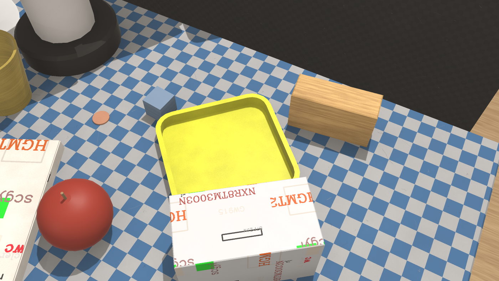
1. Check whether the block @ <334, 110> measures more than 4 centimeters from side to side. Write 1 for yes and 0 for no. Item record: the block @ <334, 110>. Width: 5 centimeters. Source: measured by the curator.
1
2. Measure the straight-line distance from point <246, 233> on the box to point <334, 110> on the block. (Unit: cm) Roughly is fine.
~15 centimeters
